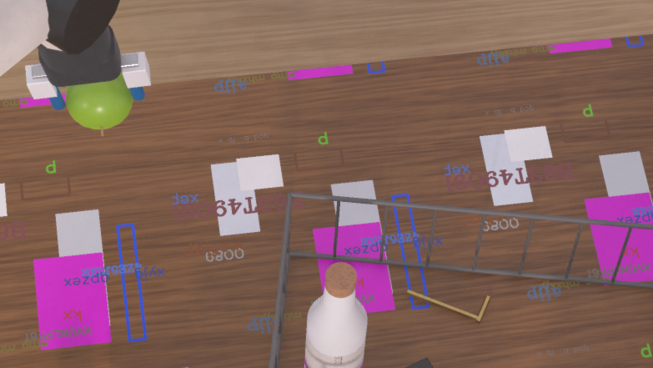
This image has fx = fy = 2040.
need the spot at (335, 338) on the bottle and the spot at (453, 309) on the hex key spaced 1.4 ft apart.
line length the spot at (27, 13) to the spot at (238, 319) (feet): 1.9
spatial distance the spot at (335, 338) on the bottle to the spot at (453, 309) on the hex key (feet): 0.7
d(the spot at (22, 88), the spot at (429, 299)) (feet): 4
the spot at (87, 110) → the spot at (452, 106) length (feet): 1.6
